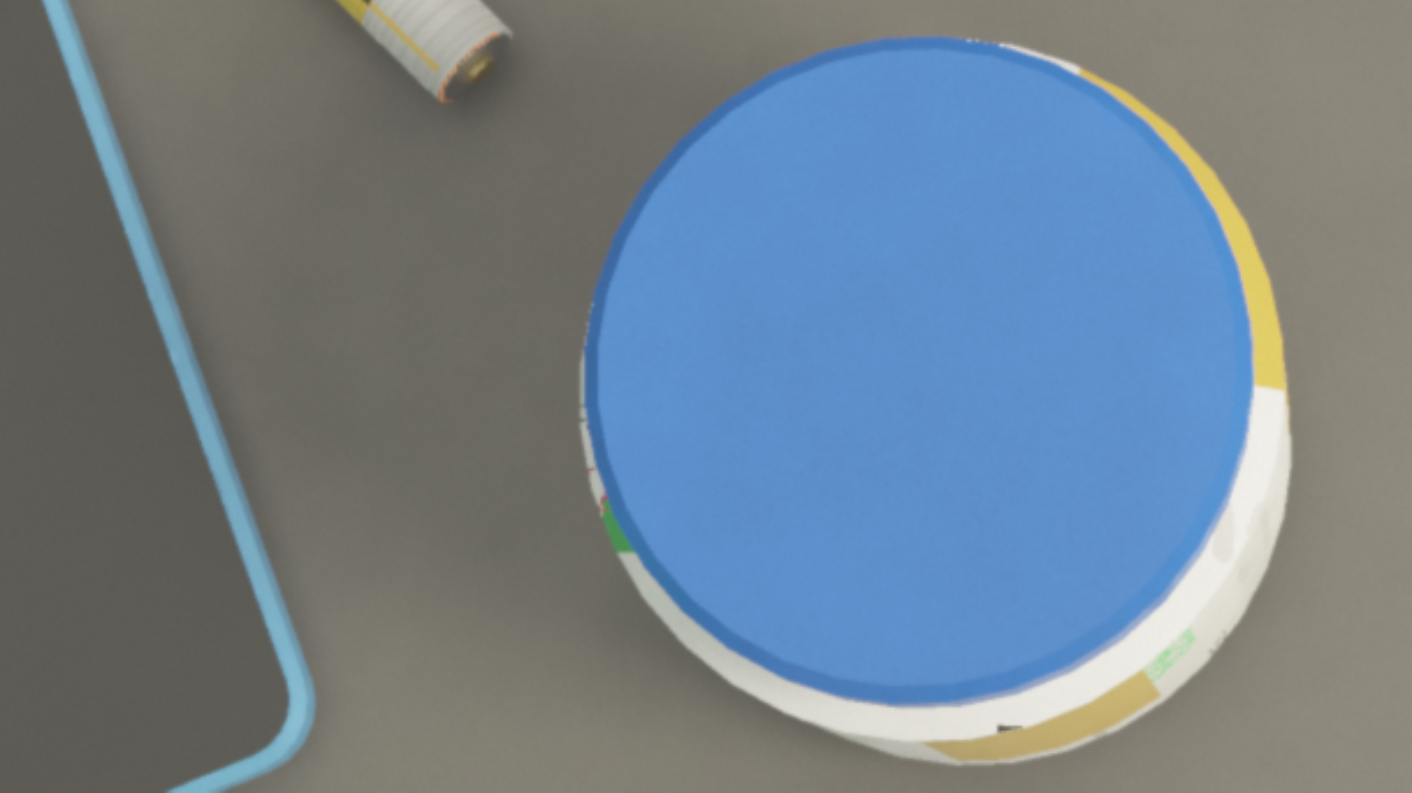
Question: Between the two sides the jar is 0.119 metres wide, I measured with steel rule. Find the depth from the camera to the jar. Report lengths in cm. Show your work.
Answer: Real span ≈ 11.9 cm (as stated)
Edges: (600, 281), (1284, 509)
Span in pixels = √((1284 - 600)² + (509 - 281)²) = 721 px
Focal length ≈ 4340 px
Distance from the camera = focal length × real span / span in pixels = 4340 × 11.9 / 721 = 71.6 cm
